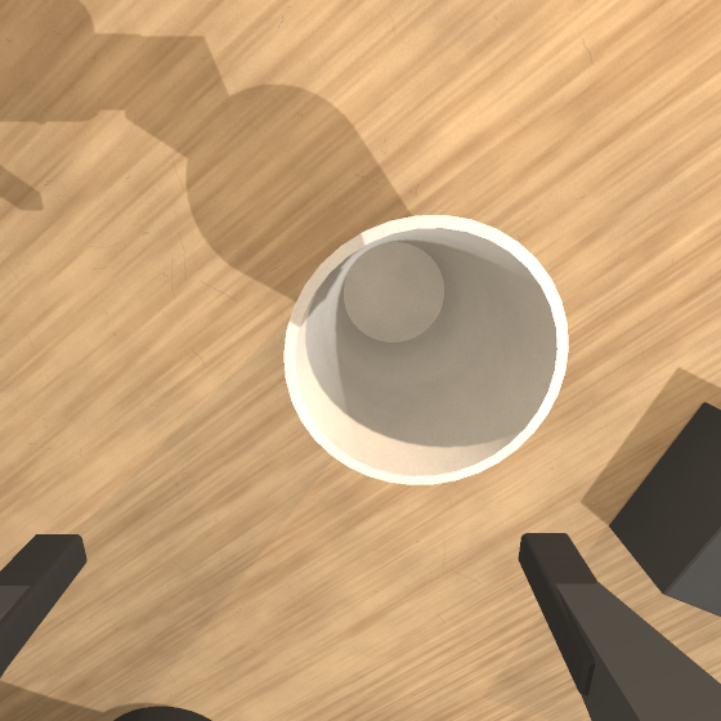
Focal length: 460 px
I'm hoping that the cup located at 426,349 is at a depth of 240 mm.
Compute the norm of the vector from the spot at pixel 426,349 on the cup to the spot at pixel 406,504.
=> About 98 mm.
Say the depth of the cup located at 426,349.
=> That's 201 mm.
